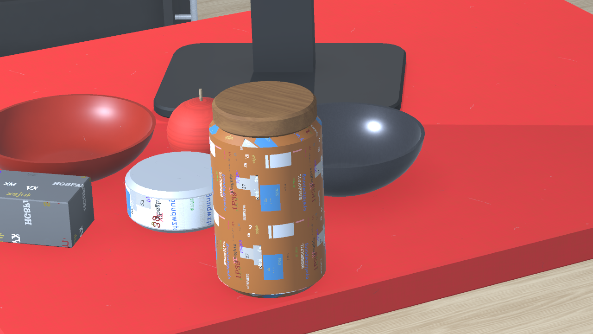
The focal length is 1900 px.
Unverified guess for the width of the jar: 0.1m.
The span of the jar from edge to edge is 0.08m.
